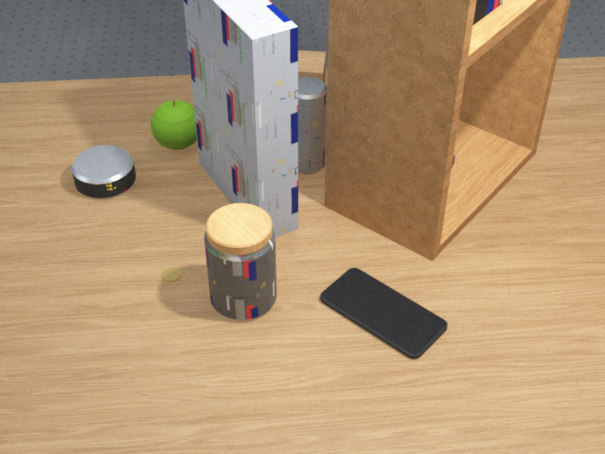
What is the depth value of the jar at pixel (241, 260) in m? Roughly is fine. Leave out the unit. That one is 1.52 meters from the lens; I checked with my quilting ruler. 1.52
